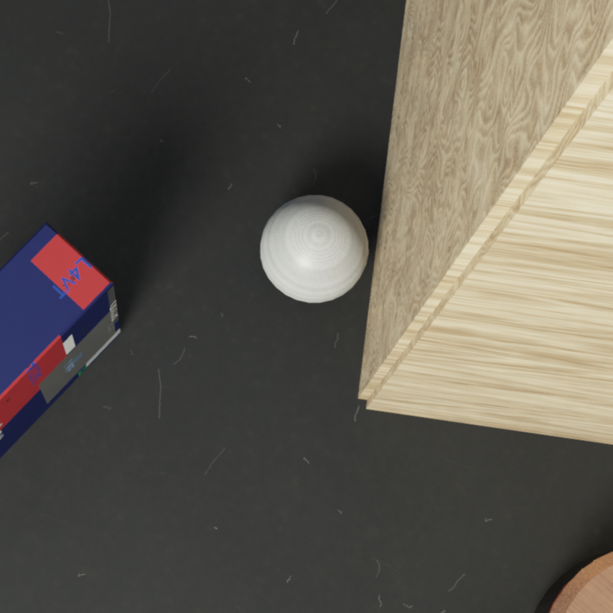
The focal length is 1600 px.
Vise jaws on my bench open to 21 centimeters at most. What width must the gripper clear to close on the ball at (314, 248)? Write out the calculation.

Distance from the camera ≈ 58.2 cm
Opposite edges: (260, 248), (367, 248)
Apparent size = 367 - 260 = 107 px
Actual size = distance from the camera * apparent size / focal length = 58.2 * 107 / 1600 = 3.9 cm
